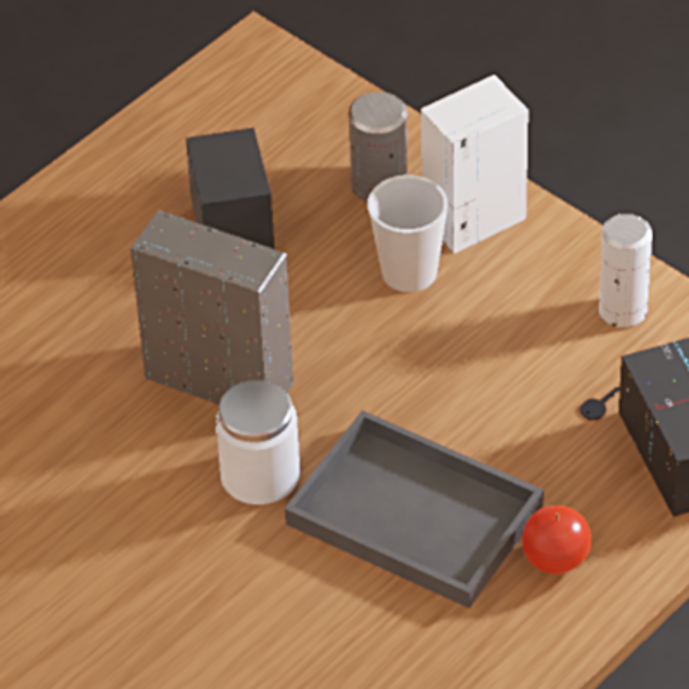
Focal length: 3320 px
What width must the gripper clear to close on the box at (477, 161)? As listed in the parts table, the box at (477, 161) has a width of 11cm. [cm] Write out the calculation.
Actual size ≈ 11.0 cm (from the question)
There's nothing to calculate: the width is 11.0 cm.
